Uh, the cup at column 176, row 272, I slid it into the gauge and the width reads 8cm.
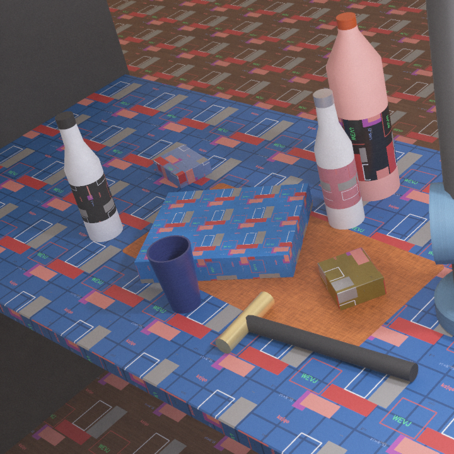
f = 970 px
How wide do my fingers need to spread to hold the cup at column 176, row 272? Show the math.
True span ≈ 8.0 cm, as given
No estimate is needed, so the answer is 8.0 cm.
